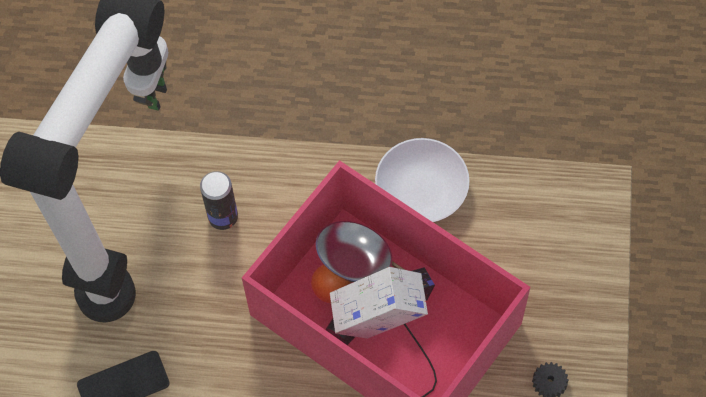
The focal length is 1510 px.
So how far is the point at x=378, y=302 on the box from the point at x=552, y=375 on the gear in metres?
0.35 m
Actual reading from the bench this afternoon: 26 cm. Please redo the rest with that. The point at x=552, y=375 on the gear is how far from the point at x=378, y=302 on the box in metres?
0.26 m
